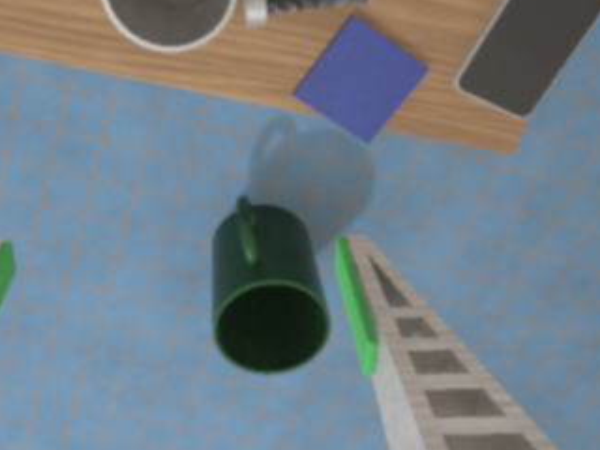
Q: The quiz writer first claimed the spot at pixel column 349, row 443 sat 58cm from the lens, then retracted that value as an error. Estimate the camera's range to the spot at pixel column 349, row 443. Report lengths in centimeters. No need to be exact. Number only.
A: 74
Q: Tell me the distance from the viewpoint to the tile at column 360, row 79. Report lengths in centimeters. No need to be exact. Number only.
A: 52
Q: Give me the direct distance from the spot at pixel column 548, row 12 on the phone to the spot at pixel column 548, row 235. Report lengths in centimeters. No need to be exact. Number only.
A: 21
